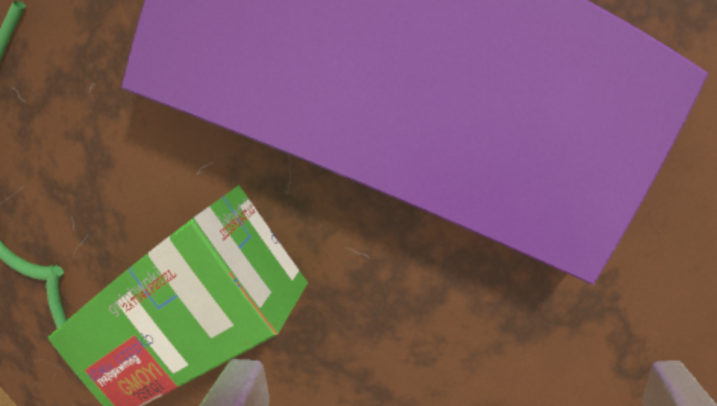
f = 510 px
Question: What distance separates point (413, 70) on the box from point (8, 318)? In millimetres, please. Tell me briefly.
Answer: Straight-line distance, point (413, 70) on the box to point (8, 318): 228 millimeters.

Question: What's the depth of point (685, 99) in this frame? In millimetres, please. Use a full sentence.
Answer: In camera coordinates, point (685, 99) has a depth of 117 millimeters.

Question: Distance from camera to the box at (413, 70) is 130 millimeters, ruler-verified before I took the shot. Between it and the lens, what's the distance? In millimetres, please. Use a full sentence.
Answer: The depth at the box at (413, 70) is 130 millimeters.

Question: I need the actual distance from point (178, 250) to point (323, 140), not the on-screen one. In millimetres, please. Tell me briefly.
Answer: Straight-line distance, point (178, 250) to point (323, 140): 52 millimeters.

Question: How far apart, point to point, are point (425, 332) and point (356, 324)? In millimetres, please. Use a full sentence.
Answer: Measured in 3D, the distance from point (425, 332) to point (356, 324) is 24 millimeters.

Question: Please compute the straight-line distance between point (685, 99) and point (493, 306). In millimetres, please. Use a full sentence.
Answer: The straight-line distance between point (685, 99) and point (493, 306) is 93 millimeters.

